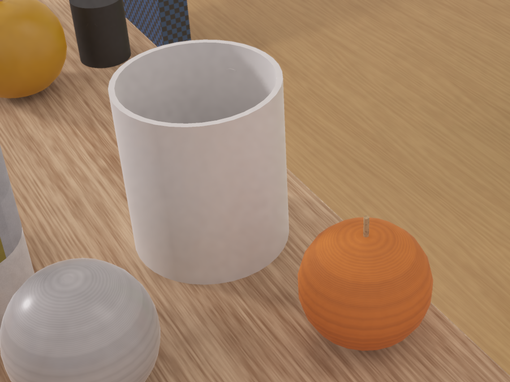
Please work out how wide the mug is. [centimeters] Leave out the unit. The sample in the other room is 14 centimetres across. 8.1
